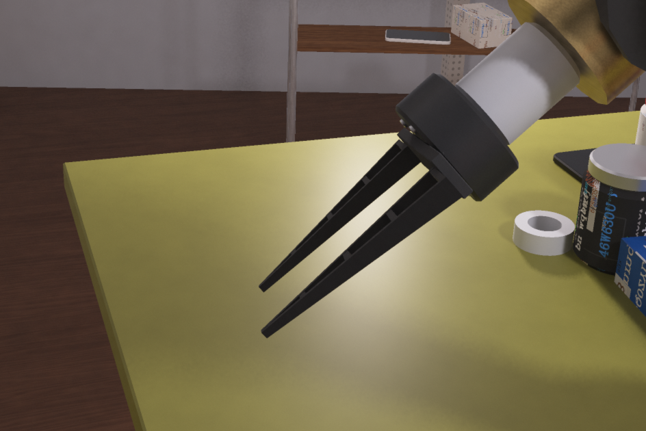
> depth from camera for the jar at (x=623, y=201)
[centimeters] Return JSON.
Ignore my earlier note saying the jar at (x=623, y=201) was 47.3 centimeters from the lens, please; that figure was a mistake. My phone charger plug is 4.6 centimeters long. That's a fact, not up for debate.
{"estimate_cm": 99.8}
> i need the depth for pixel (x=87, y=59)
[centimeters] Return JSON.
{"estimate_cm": 399.1}
